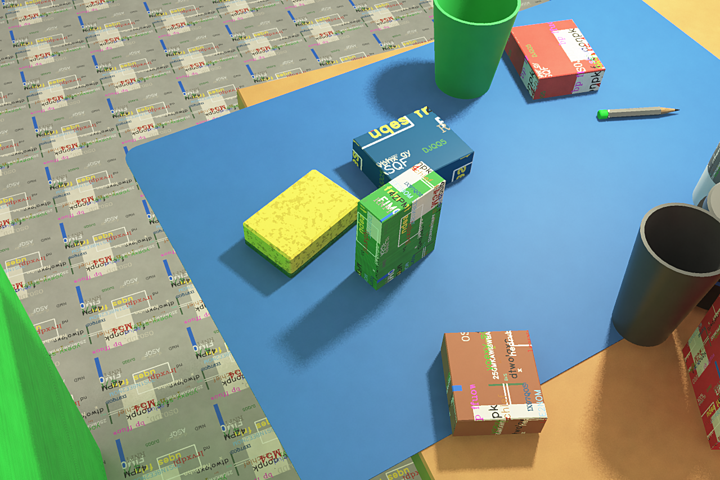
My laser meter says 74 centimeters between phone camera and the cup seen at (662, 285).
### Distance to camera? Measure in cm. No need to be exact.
74 centimeters

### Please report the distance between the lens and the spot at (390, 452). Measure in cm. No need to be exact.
75 centimeters

